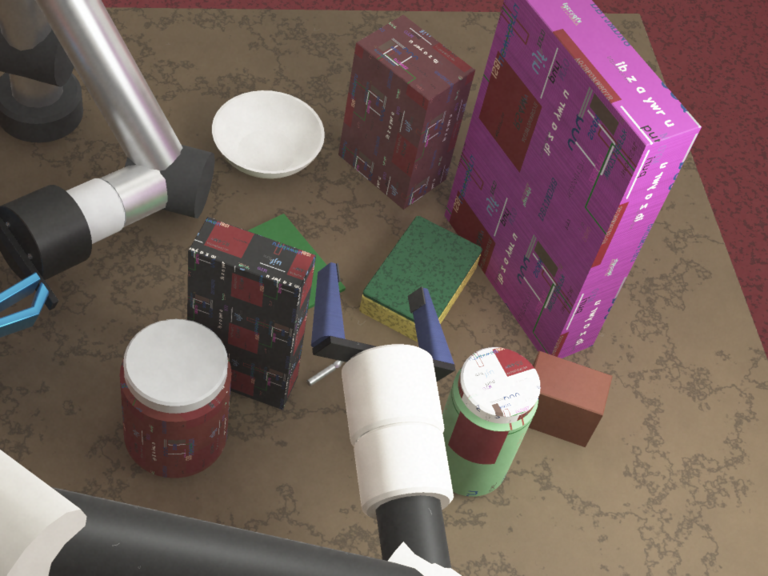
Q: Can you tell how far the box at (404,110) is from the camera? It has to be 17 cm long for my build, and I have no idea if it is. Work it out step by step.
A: Real size ~ 17.0 cm
Opposite edges: (380, 189), (423, 29)
Apparent size = sqrt((423 - 380)**2 + (189 - 29)**2) = 166 px
Focal length ~ 1230 px
Distance = focal length * real size / apparent size = 1230 * 17.0 / 166 = 126.0 cm
